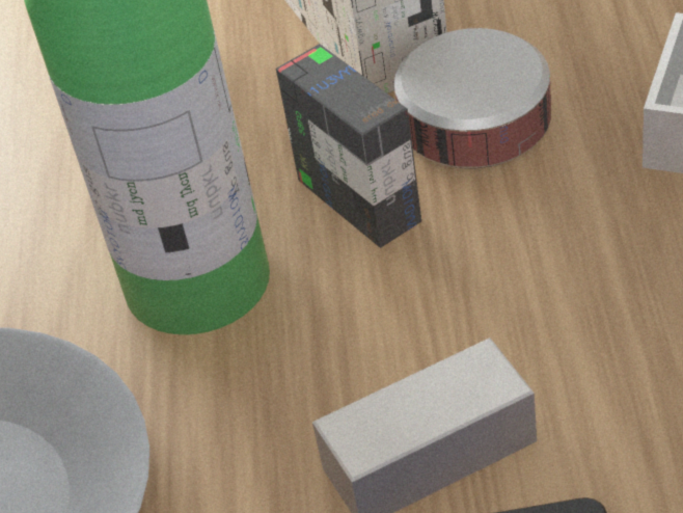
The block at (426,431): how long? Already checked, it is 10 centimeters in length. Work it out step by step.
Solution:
Physical span ≈ 10.0 cm (as stated)
No estimate is needed, so the answer is 10.0 cm.
